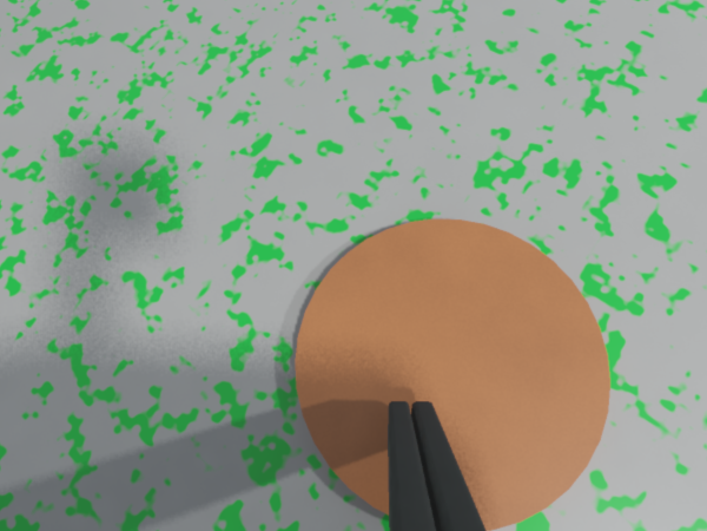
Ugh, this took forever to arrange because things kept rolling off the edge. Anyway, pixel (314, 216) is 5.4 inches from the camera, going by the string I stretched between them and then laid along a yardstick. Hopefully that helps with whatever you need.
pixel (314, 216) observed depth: 5.4 inches.
